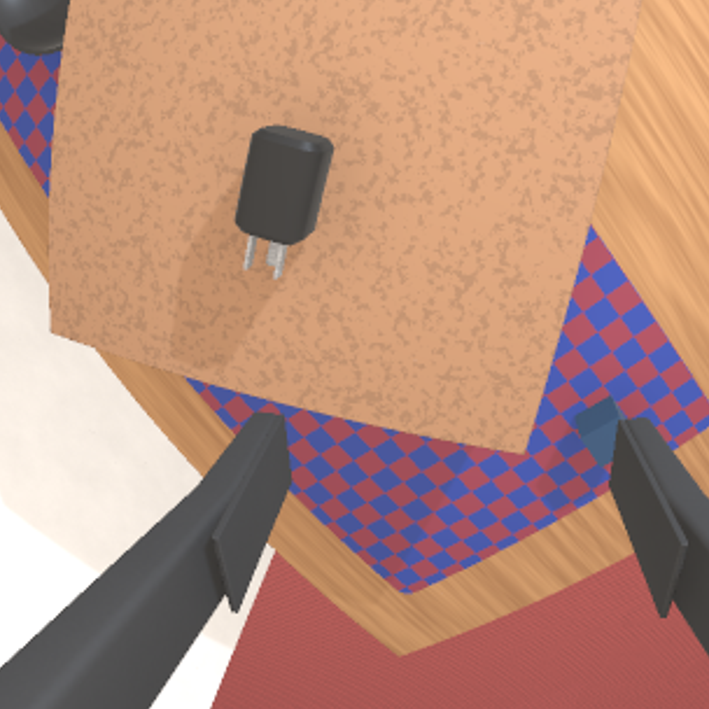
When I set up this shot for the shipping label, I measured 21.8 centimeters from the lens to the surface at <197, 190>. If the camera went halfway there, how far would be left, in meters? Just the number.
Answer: 0.109
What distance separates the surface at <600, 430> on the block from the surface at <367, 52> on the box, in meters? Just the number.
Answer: 0.208
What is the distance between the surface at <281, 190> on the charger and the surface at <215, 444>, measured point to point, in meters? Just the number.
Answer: 0.215
